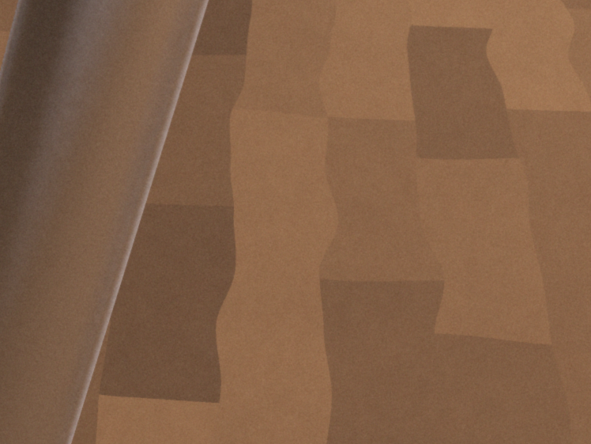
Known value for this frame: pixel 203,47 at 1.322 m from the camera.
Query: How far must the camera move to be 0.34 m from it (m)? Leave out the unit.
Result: 0.982
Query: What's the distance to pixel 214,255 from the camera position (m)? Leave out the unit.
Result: 1.092
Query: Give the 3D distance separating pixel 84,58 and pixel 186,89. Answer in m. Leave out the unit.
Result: 0.768
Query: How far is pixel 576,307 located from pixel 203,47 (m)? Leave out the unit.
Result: 0.382
